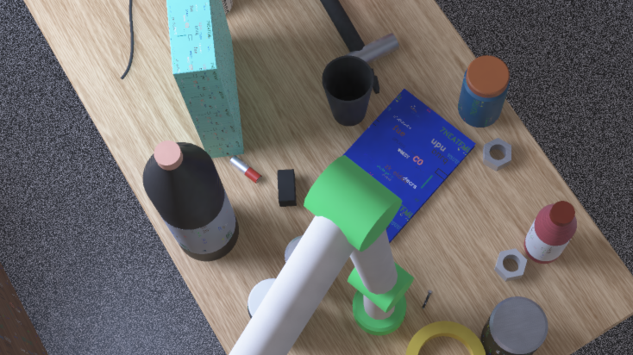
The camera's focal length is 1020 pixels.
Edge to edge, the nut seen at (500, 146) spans 0.04 m.
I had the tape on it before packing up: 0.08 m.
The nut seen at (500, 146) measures 0.08 m across.
